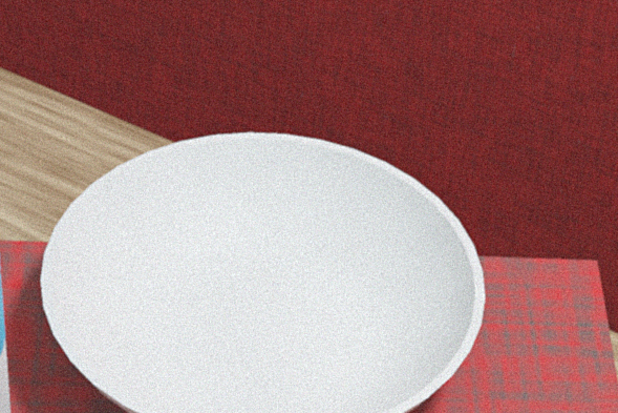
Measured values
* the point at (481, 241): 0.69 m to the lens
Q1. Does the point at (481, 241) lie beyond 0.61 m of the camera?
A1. Yep

